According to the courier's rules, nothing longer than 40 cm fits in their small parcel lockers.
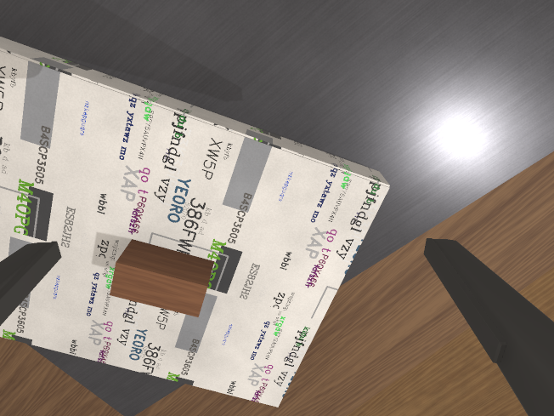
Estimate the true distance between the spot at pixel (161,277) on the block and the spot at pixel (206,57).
11.3 cm
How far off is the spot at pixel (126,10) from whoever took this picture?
About 18.9 cm.
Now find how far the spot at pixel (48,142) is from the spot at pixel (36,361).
They're about 17.6 cm apart.
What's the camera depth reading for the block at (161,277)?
About 19.5 cm.
